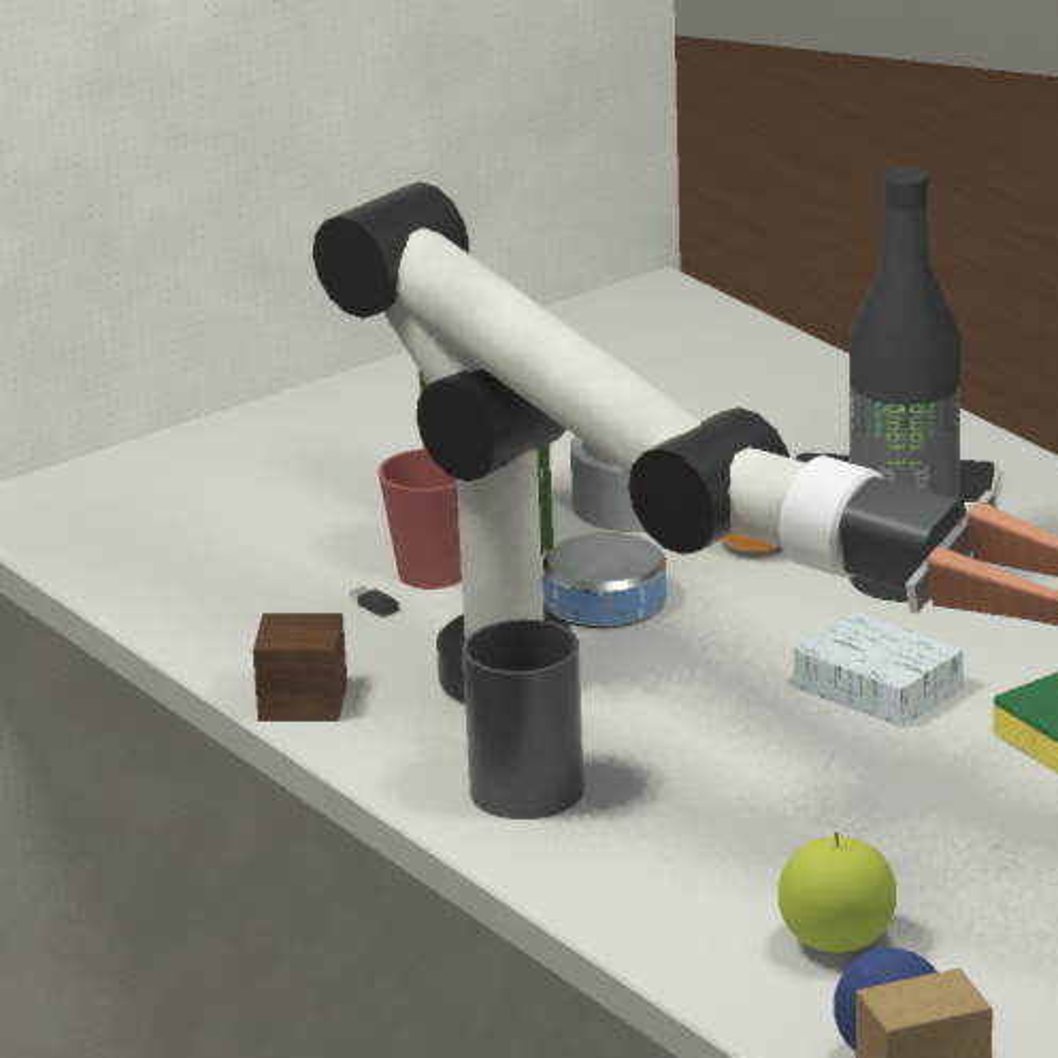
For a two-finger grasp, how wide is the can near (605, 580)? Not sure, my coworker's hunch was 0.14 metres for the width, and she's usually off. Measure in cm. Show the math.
Distance from the camera ≈ 296.0 cm
Opposite edges: (543, 580), (665, 580)
Size in pixels = 665 - 543 = 122 px
Focal length ≈ 4330 px
Physical size = distance from the camera · size in pixels / focal length = 296.0 · 122 / 4330 = 8.3 cm
